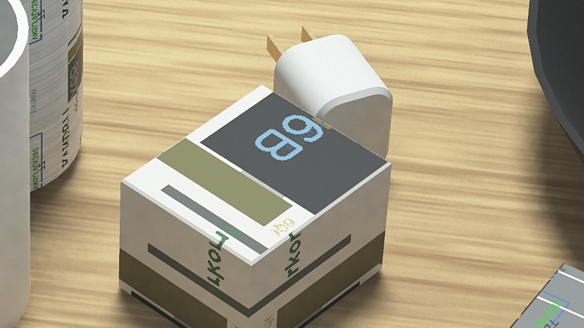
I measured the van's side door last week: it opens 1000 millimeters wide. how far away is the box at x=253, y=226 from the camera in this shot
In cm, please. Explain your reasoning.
Real size ≈ 8.3 cm
Endpoints: (145, 304), (358, 144)
Size in pixels = √((358 − 145)² + (304 − 144)²) = 266 px
Focal length ≈ 3230 px
Depth = focal length × real size / size in pixels = 3230 × 8.3 / 266 = 100.8 cm
